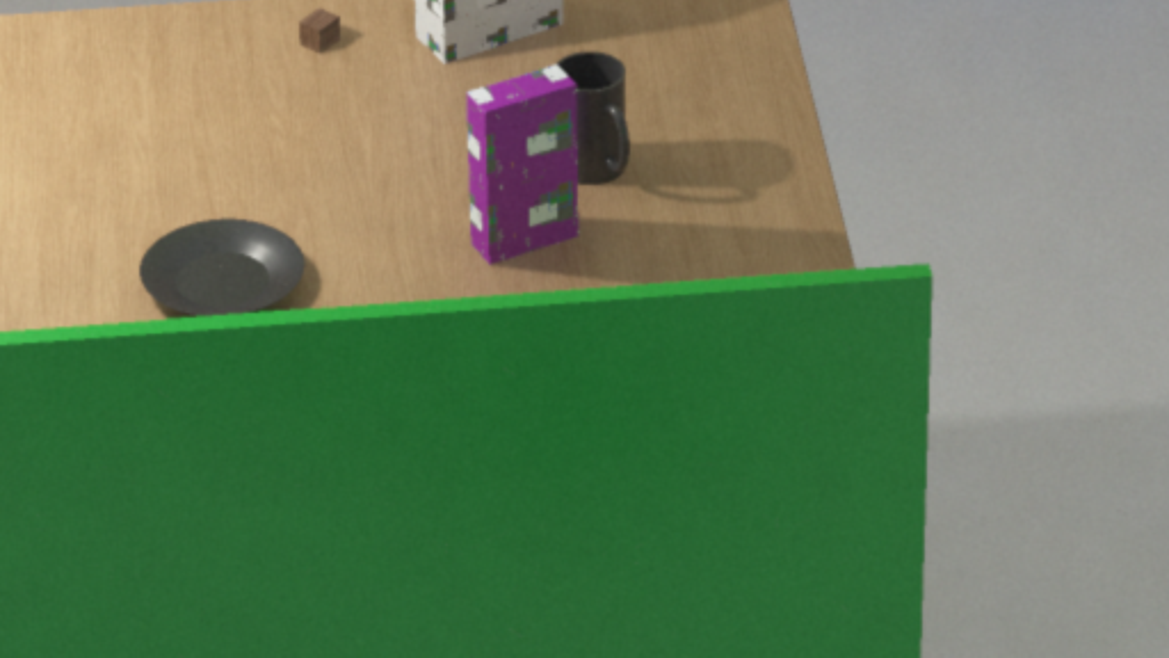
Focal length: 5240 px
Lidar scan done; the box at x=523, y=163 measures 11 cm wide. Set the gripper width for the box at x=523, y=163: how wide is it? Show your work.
True size = 11.0 cm (your figure)
There's nothing to calculate: the width is 11.0 cm.
